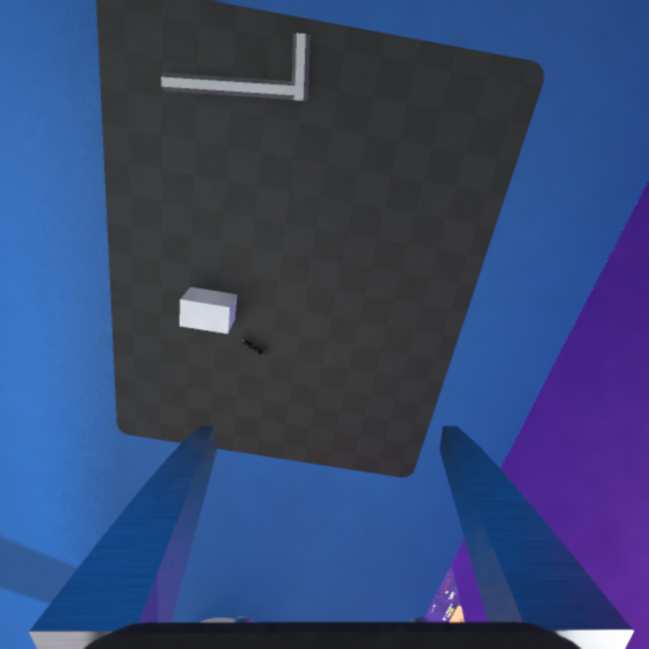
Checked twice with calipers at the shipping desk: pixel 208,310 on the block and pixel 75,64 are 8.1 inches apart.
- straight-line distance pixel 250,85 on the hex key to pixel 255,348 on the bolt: 8.7 inches
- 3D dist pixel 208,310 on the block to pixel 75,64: 8.1 inches
